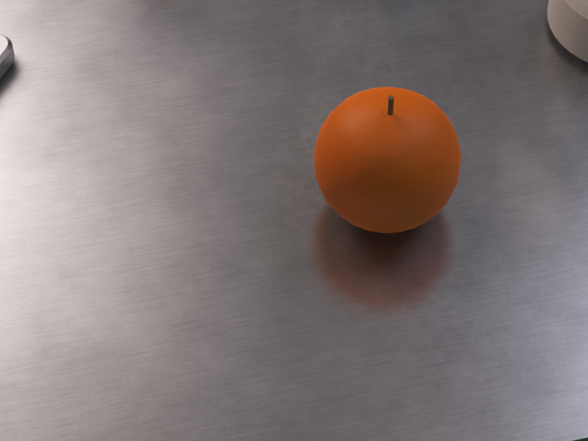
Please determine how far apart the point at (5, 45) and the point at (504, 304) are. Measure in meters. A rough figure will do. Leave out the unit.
0.29

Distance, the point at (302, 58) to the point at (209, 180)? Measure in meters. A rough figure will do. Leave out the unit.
0.09

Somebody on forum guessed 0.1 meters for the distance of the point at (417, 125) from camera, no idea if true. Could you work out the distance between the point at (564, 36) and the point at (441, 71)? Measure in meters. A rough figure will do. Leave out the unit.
0.07

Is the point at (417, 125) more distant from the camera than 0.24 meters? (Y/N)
Y

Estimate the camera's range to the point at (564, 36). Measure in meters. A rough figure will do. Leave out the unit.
0.73

